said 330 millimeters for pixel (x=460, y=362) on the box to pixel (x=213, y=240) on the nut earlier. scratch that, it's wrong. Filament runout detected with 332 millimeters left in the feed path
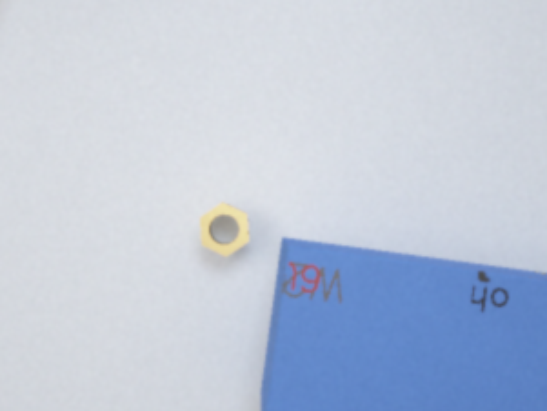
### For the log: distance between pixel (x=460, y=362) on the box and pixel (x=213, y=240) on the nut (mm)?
105

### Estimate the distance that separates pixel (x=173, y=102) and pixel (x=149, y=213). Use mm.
48

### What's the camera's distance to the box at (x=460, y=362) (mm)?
217

